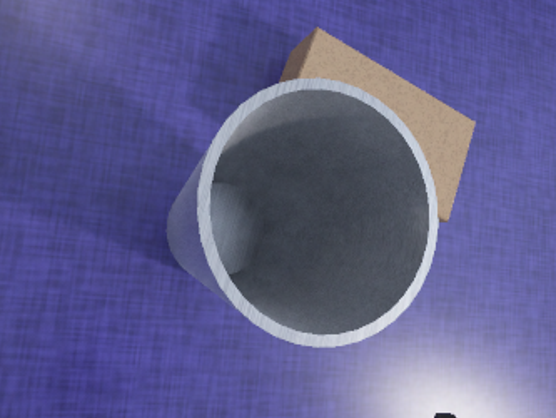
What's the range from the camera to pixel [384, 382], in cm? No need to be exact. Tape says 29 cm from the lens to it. 29
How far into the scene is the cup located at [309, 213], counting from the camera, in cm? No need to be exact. 22
